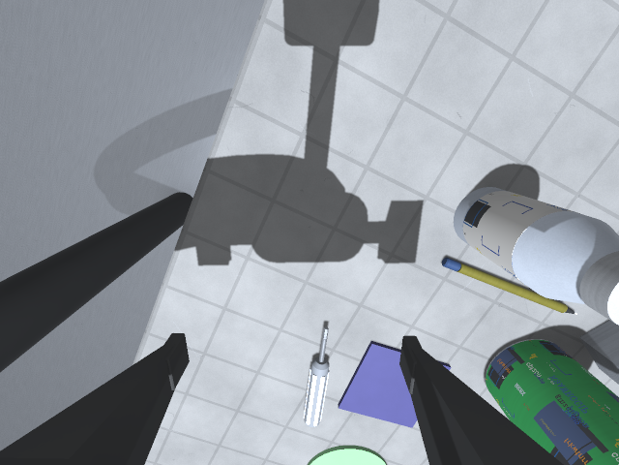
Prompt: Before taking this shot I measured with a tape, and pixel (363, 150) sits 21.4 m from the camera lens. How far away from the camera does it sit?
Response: It looks closer to 21.4 cm, so I'd double-check that 21.4 m.

